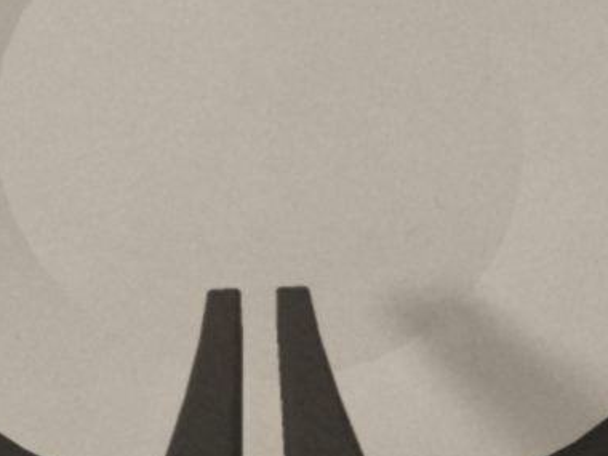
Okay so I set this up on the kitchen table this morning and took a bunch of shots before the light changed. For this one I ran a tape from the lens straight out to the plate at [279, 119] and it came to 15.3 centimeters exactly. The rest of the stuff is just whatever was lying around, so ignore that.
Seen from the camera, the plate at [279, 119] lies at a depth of 15.3 centimeters.
